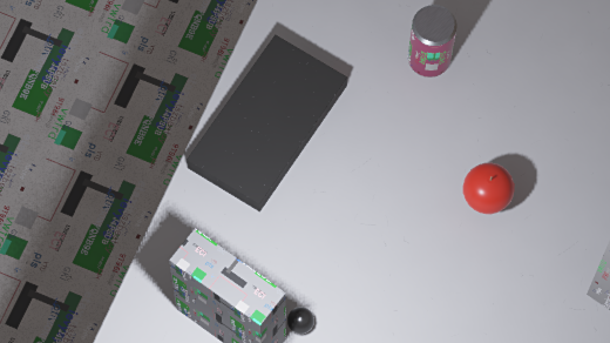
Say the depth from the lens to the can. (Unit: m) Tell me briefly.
3.2 m, roughly.
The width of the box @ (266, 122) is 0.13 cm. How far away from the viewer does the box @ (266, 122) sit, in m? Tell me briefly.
Depth: 3.25 m.
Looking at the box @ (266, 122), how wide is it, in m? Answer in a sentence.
Roughly 0.13 m. The 0.13 cm figure must have the wrong number or unit.
